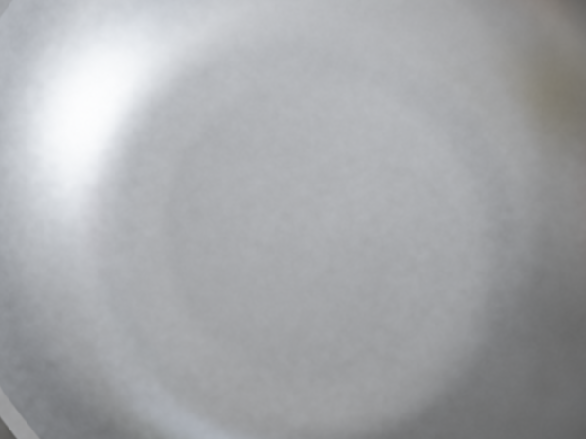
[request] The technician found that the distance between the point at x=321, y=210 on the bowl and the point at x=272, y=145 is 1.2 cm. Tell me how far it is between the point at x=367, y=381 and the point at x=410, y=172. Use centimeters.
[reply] 3.1 cm
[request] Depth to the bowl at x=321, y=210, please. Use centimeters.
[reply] 27.6 cm
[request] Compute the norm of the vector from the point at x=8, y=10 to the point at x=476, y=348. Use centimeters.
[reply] 8 cm
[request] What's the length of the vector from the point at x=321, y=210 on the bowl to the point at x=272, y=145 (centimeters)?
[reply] 1.2 cm
